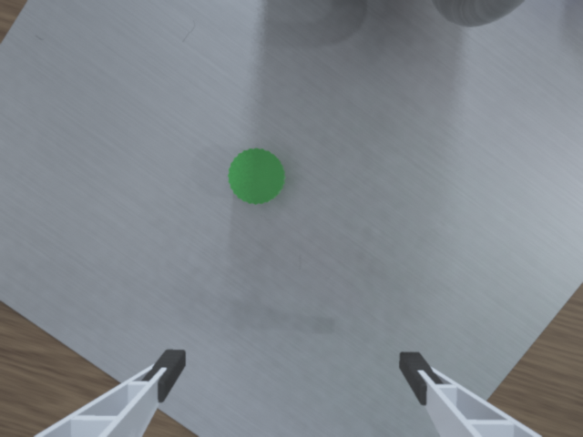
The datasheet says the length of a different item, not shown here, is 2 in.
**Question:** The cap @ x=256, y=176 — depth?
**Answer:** approximately 6.2 in

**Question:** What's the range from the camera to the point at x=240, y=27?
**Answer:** approximately 6.6 in

